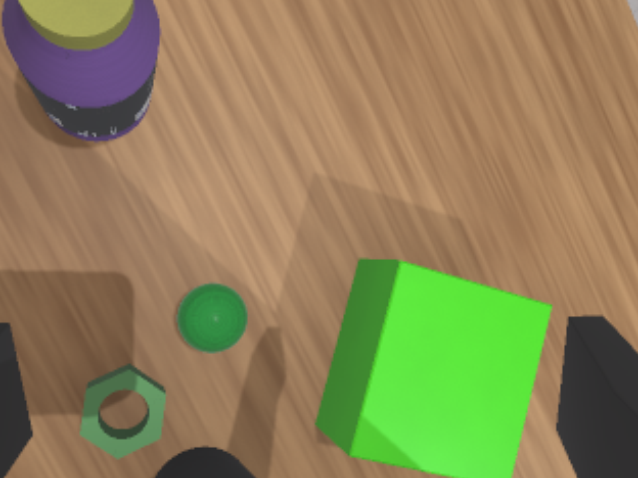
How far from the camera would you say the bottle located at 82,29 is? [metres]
Approximately 0.189 m.

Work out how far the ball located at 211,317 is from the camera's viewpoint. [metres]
Approximately 0.296 m.

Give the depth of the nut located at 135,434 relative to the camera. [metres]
Approximately 0.301 m.

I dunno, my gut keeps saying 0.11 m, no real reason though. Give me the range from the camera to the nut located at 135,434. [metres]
Approximately 0.301 m.

